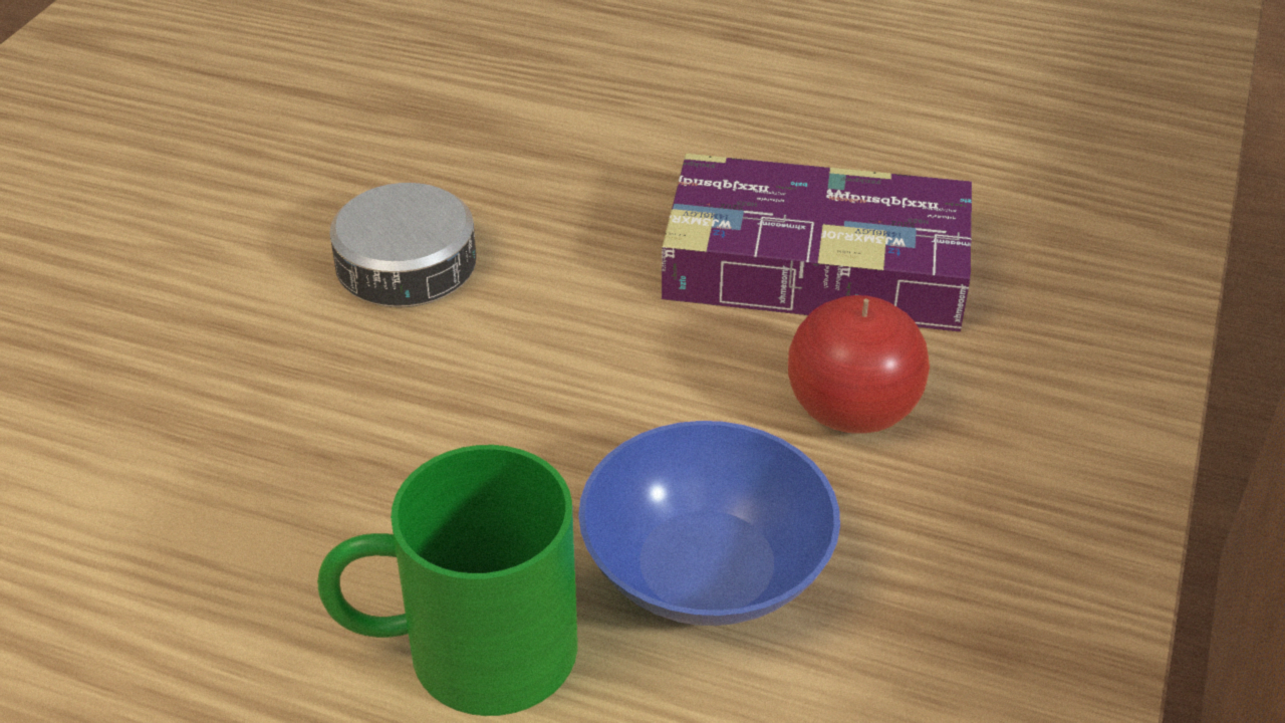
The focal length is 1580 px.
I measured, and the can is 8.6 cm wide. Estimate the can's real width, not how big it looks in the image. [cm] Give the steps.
Real size ≈ 8.6 cm (given)
Answer: 8.6 cm
